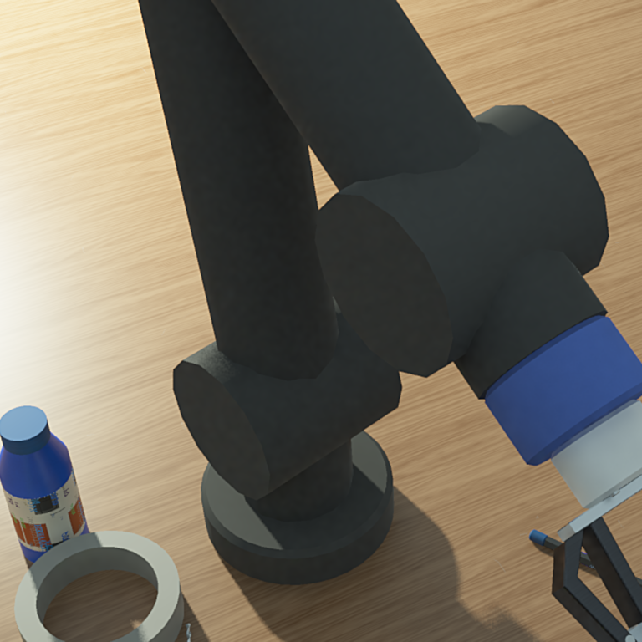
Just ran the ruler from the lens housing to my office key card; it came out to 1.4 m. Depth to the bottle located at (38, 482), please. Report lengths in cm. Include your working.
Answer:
Real size ≈ 4.4 cm
Edges: (3, 491), (72, 470)
Size in pixels = √((72 - 3)² + (491 - 470)²) = 72 px
Focal length ≈ 1450 px
Distance from the camera = focal length · real size / size in pixels = 1450 · 4.4 / 72 = 88.6 cm
